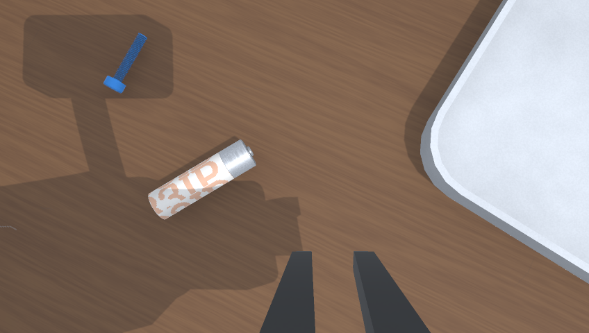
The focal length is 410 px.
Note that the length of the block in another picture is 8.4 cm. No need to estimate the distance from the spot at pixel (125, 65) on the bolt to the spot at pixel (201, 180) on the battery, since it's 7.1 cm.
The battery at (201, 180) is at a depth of 18.4 cm.
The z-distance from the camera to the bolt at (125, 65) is 20.1 cm.
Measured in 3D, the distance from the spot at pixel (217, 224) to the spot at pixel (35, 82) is 11.9 cm.
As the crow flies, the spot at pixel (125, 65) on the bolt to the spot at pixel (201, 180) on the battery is 7.1 cm.
